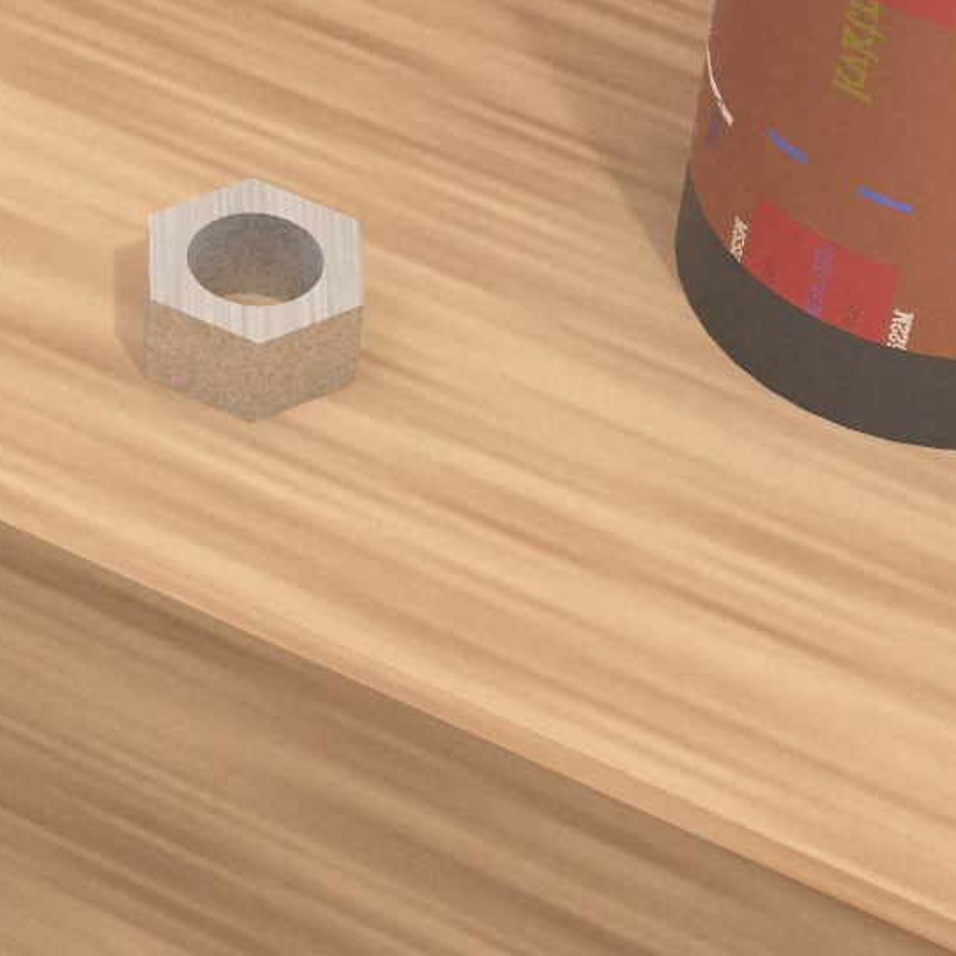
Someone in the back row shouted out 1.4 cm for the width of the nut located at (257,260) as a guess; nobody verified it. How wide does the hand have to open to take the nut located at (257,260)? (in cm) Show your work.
Depth ~ 53.7 cm
Opposite edges: (144, 300), (363, 300)
Size in pixels = 363 - 144 = 219 px
Focal length ~ 4480 px
Real size = depth * size in pixels / focal length = 53.7 * 219 / 4480 = 2.6 cm
